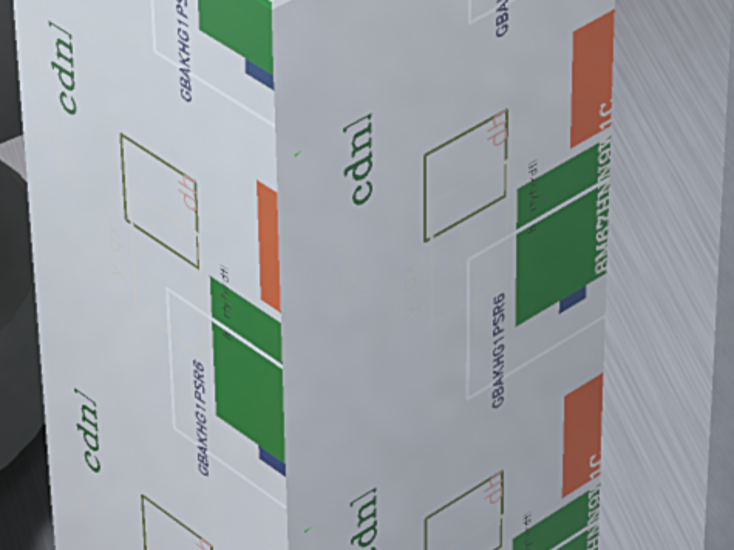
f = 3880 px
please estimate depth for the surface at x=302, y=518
25.9 inches
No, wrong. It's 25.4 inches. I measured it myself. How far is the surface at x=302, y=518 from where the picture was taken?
25.4 inches
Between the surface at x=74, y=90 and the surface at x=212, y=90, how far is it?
1.5 inches
